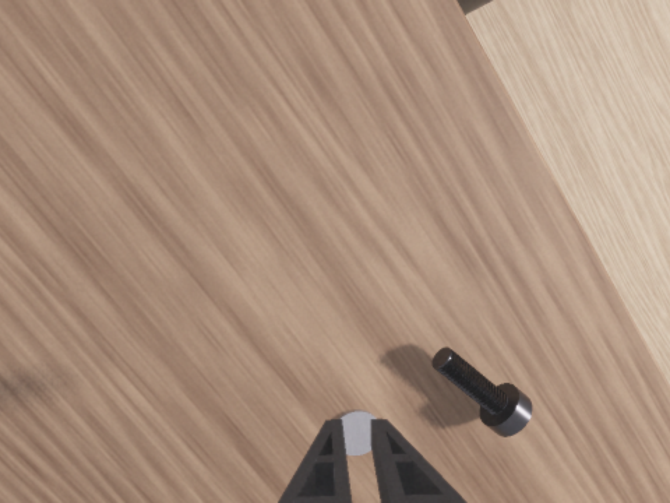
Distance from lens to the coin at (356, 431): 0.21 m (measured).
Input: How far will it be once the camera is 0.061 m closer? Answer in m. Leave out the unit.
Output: 0.149
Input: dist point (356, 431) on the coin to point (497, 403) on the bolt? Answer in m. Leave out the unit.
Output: 0.054
